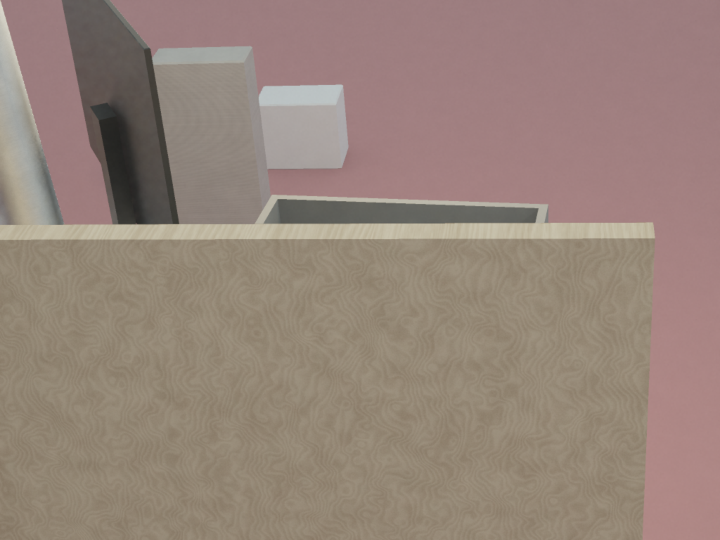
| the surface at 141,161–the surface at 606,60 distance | 2.88 m |
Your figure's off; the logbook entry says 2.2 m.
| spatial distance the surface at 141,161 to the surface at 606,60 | 2.2 m |
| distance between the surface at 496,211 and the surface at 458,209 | 0.04 m |
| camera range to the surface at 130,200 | 1.43 m |
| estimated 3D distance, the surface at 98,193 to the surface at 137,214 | 1.49 m |
